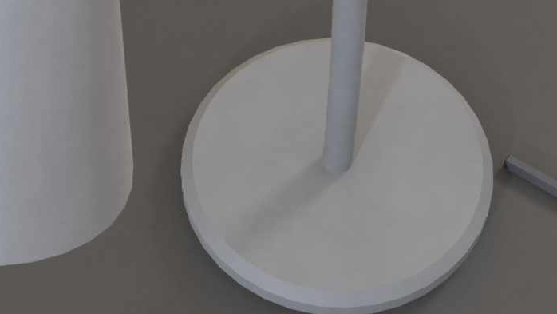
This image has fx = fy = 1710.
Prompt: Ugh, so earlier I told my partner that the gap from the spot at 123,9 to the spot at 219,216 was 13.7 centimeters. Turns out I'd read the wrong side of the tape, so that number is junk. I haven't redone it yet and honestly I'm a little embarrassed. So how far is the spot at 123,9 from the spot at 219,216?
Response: A string stretched from the spot at 123,9 to the spot at 219,216 would measure 13.1 centimeters.

